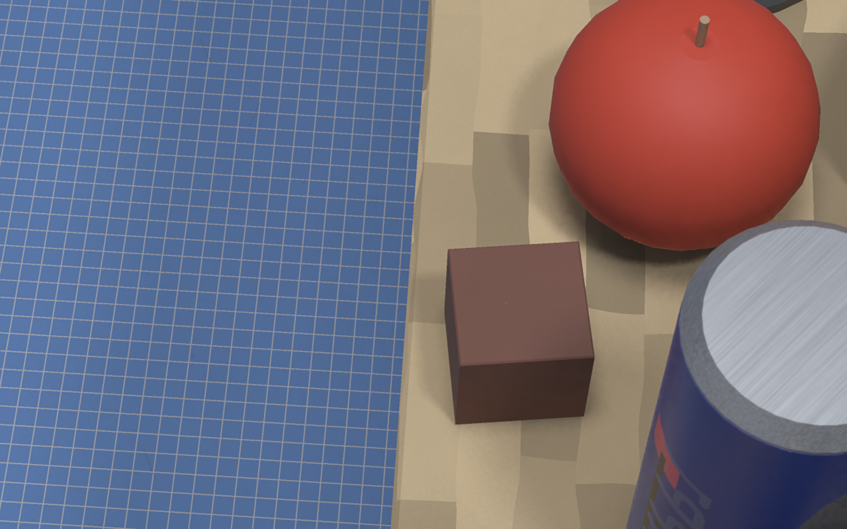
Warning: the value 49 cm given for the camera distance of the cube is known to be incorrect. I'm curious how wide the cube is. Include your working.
Distance from the camera ≈ 55.7 cm
Opposite edges: (447, 337), (590, 328)
Apparent size = sqrt((590 - 447)^2 + (337 - 328)^2) = 143 px
Focal length ≈ 2210 px
Real size = distance from the camera * apparent size / focal length = 55.7 * 143 / 2210 = 3.6 cm
